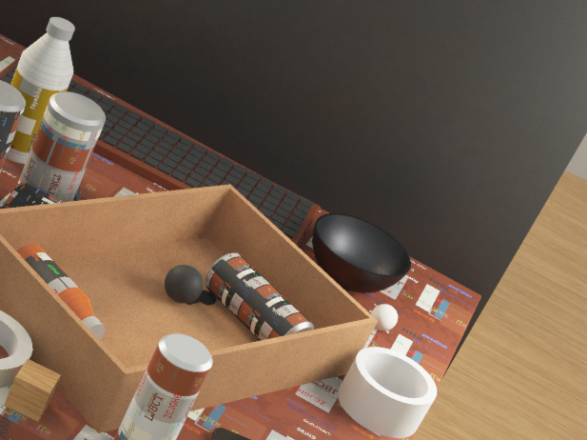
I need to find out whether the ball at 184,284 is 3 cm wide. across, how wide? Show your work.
Depth ≈ 183.4 cm
Edge pixels: (170, 270), (197, 298)
Span in the image = √((197 - 170)² + (298 - 270)²) = 39 px
Focal length ≈ 1680 px
Actual span = depth × span in the image / focal length = 183.4 × 39 / 1680 = 4.3 cm
